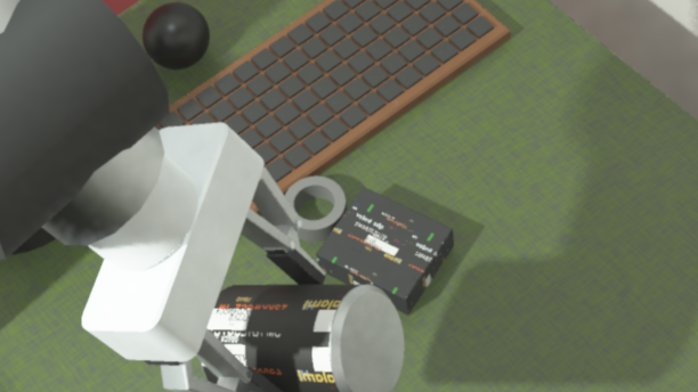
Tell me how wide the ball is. approximately 0.055 metres
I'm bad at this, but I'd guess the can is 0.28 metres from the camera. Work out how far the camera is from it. approximately 0.906 metres
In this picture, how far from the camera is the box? approximately 1.154 metres
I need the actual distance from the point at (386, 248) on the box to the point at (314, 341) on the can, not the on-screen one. approximately 0.259 metres
